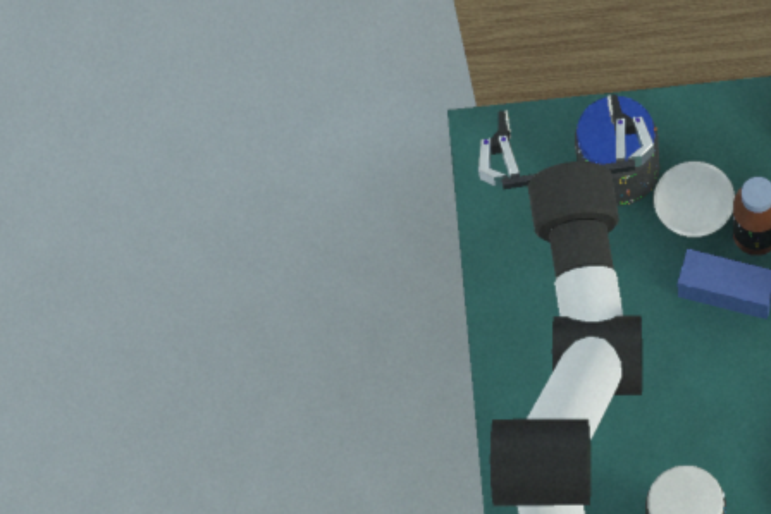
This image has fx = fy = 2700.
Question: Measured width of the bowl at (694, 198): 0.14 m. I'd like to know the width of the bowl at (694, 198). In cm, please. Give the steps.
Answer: Physical span = 14.0 cm (as stated)
There's nothing to calculate: the width is 14.0 cm.
